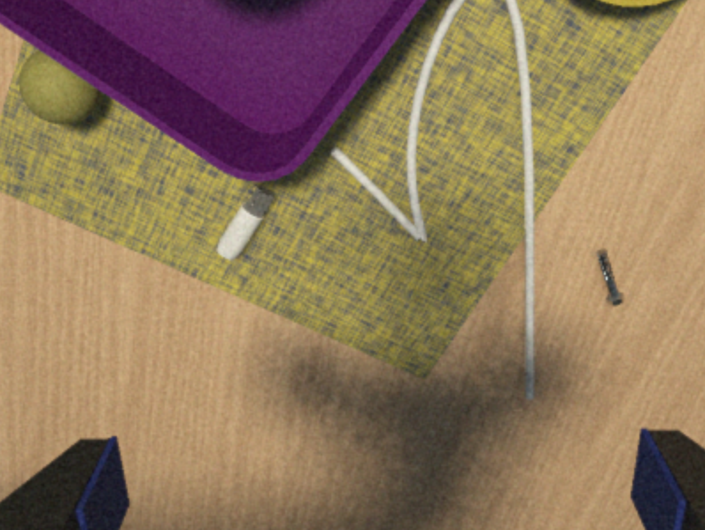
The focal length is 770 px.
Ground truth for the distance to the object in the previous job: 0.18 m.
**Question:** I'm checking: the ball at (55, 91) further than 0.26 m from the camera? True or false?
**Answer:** true

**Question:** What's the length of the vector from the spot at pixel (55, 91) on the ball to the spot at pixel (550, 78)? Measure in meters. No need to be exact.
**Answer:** 0.25

